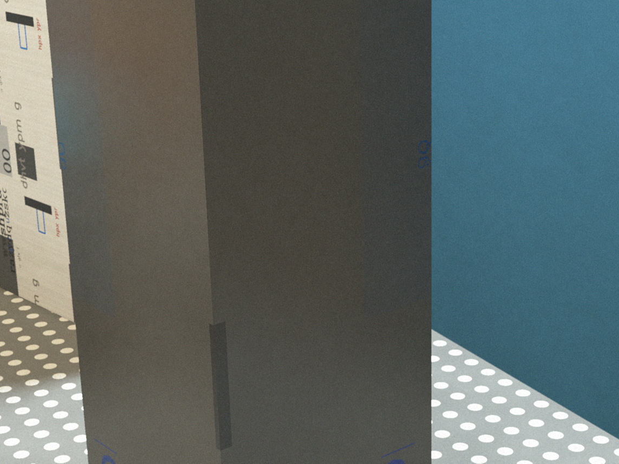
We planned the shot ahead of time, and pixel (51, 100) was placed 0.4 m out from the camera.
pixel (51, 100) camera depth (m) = 0.4
